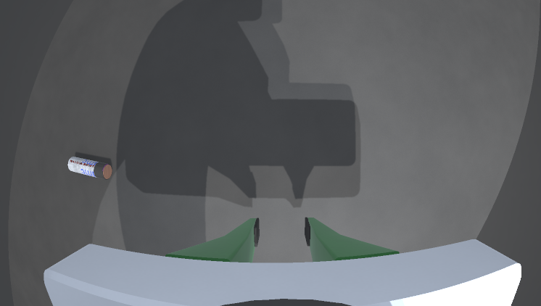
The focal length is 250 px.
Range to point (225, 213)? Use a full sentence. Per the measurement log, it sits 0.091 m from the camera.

The z-distance from the camera to point (225, 213) is 0.091 m.

